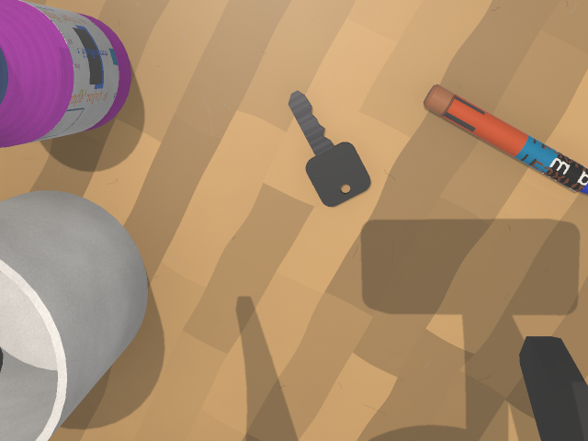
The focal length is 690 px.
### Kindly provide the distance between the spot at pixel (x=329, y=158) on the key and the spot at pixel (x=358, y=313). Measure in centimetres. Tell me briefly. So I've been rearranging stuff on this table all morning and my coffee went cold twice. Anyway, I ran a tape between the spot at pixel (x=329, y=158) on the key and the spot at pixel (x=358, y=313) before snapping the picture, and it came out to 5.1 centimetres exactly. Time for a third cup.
No need to estimate: it's 5.1 cm.

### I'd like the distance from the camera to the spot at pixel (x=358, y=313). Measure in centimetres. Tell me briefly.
It's 22.1 cm away.

